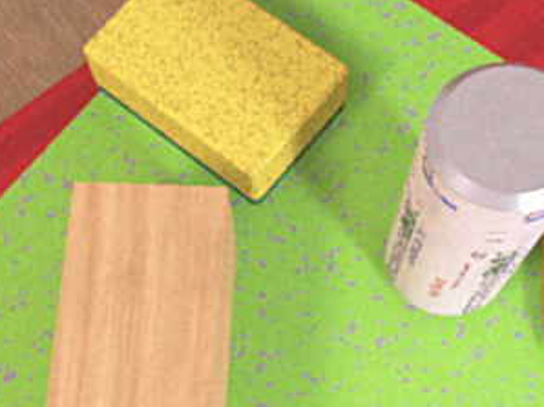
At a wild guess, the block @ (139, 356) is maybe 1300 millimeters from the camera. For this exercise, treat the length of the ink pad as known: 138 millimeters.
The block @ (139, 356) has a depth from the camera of 347 millimeters.
